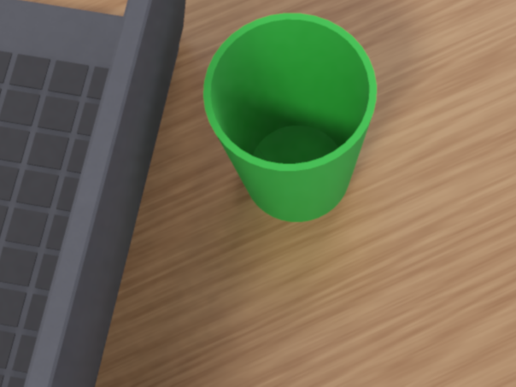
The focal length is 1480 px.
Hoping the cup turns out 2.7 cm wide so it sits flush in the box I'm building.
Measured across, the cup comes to 7 cm.
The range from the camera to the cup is 69 cm.
